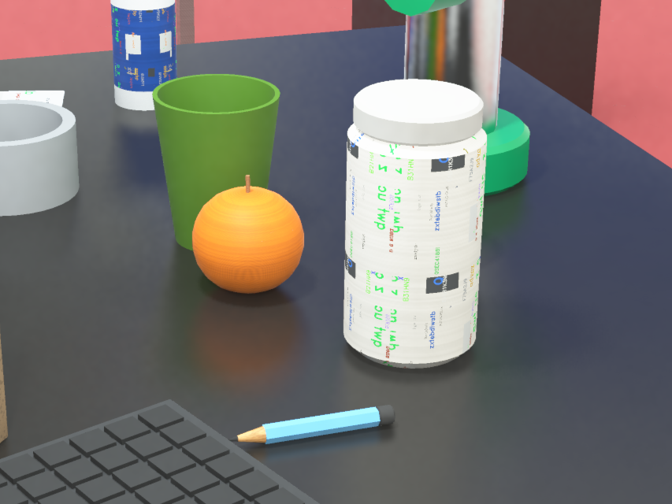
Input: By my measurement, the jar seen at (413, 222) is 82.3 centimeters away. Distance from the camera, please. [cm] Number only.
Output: 82.3
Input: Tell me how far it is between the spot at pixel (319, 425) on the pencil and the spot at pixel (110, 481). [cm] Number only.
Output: 11.7
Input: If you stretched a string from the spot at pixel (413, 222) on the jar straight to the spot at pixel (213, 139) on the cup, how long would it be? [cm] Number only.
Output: 18.2
